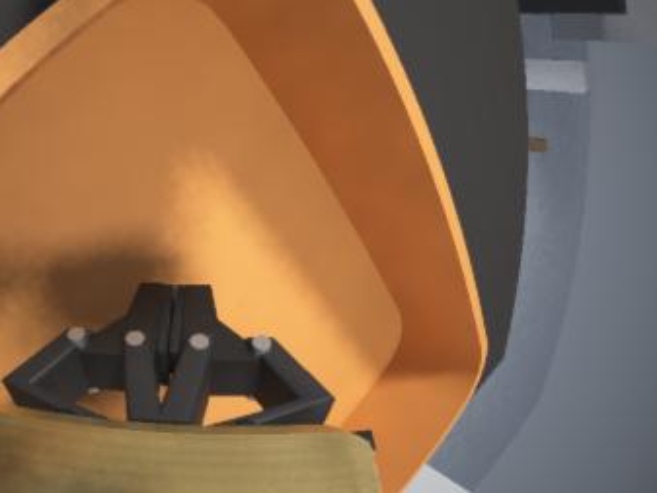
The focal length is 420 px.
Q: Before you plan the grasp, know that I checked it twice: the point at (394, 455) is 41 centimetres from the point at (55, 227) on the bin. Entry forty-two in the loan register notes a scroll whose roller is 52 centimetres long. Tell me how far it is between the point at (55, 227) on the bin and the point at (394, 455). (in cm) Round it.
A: 41
